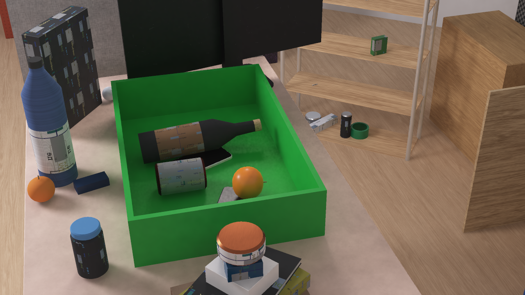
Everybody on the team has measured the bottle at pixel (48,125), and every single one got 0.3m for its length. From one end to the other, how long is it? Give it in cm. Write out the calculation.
Actual size ≈ 30.0 cm (from the question)
There's nothing to calculate: the length is 30.0 cm.
